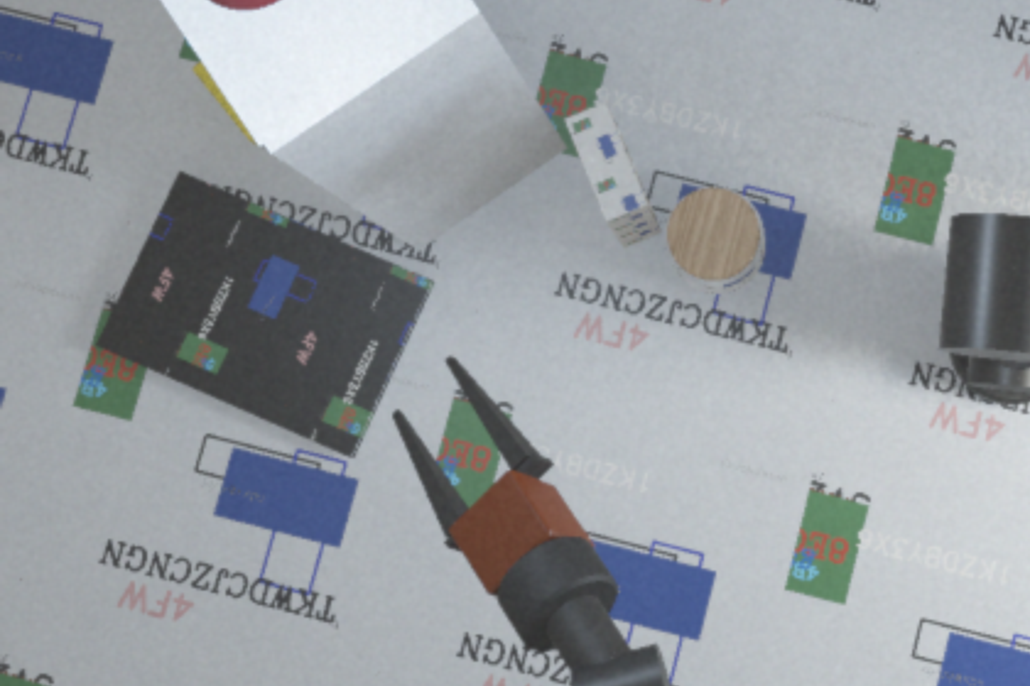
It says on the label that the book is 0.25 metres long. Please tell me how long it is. 0.25 metres
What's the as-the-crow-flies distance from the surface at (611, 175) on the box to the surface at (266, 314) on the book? 0.38 metres
